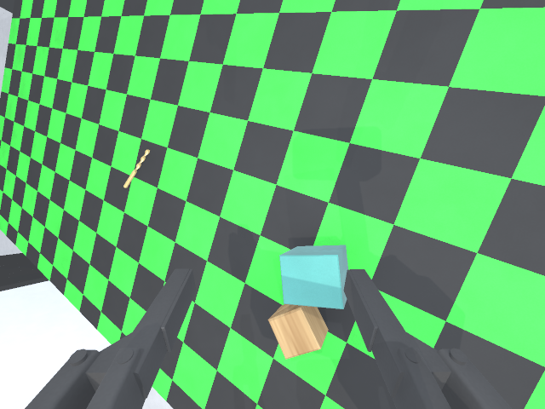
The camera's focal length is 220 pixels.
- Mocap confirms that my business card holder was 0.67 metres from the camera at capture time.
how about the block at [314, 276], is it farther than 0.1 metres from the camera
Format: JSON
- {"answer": true}
